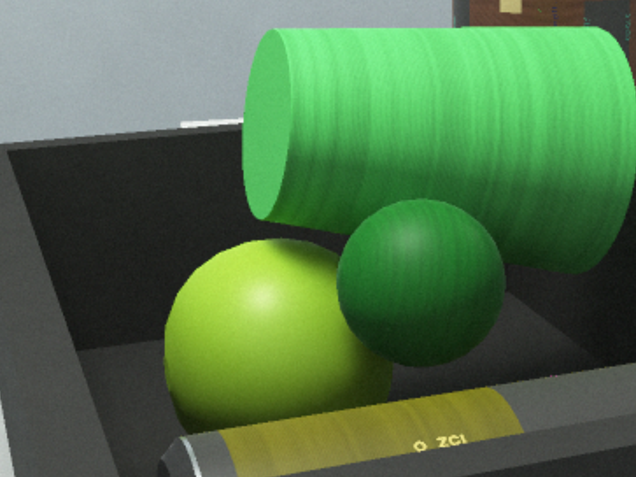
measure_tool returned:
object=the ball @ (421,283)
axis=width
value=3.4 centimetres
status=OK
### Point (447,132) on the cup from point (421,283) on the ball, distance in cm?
Approx. 3.8 centimetres

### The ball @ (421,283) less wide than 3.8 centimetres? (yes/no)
Yes

